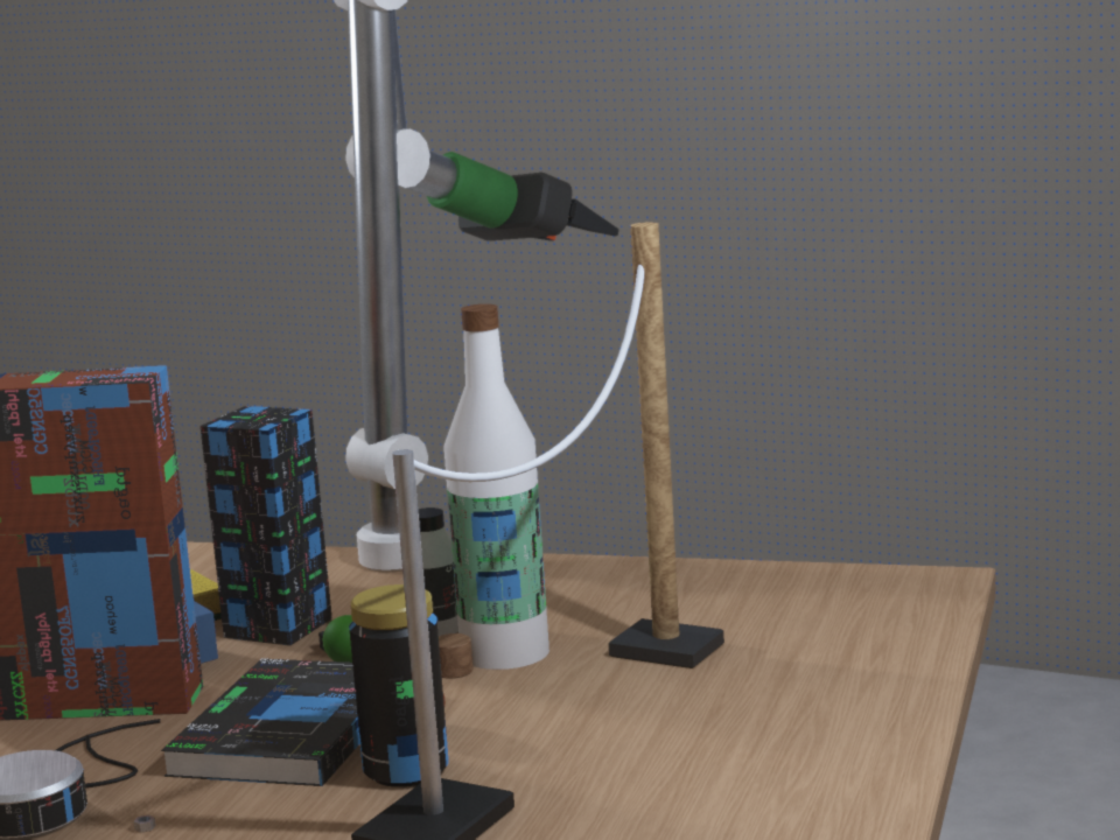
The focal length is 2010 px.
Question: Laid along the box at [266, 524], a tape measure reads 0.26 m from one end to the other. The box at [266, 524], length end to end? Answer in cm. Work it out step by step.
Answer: Physical span ≈ 26.0 cm (your figure)
There's nothing to calculate: the length is 26.0 cm.
